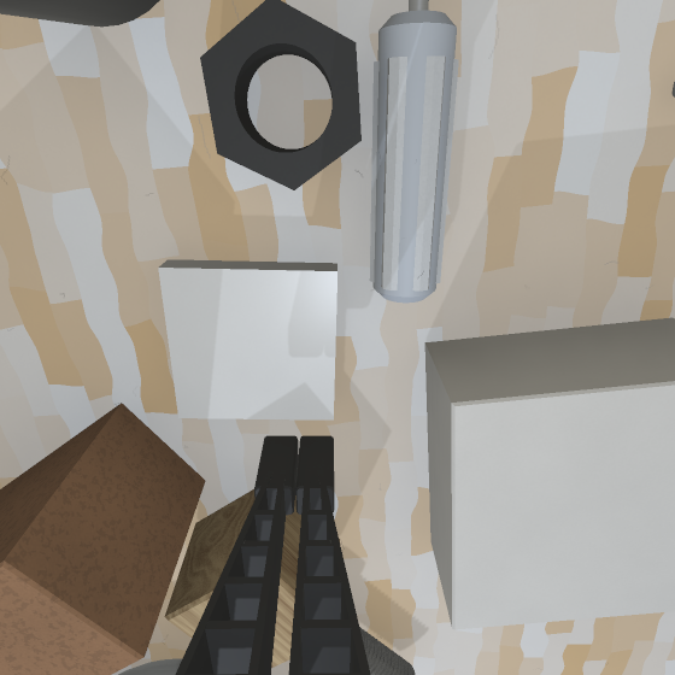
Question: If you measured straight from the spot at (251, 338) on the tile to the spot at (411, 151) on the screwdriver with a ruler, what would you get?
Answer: Estimated: 7.7 cm.

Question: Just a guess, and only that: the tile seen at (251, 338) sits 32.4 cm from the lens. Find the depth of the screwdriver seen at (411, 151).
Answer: The depth is 12.4 cm.

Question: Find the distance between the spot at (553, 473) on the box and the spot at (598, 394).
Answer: The distance is about 2.9 cm.

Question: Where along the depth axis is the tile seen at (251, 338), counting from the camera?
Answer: The depth is 15.8 cm.

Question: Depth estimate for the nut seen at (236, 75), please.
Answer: The depth is 11.7 cm.

